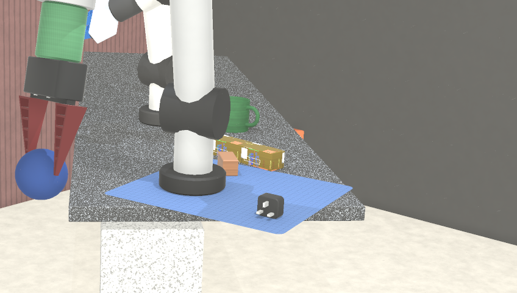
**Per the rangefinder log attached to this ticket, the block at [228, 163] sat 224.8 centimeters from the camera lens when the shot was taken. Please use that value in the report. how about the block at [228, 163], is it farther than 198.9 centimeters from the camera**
Yes.

